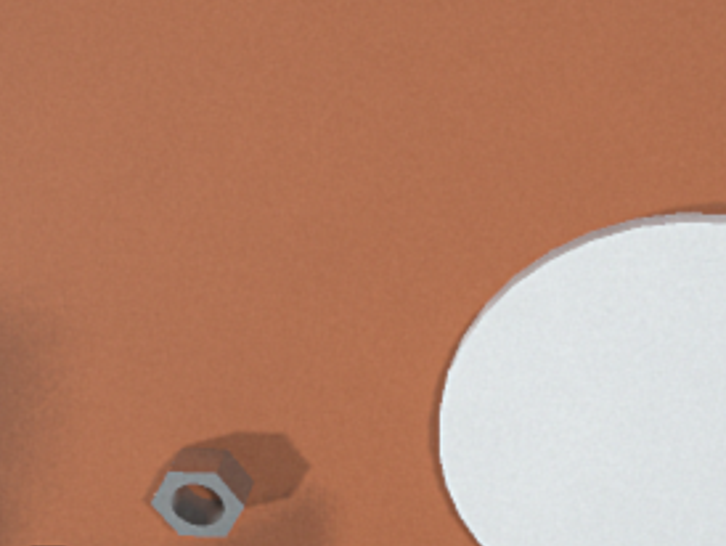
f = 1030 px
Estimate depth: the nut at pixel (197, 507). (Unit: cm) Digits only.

21.8

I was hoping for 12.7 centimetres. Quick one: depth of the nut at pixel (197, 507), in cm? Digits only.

21.8

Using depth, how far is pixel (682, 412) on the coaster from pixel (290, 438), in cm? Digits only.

7.8

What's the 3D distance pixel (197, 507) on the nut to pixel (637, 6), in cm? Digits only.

13.1

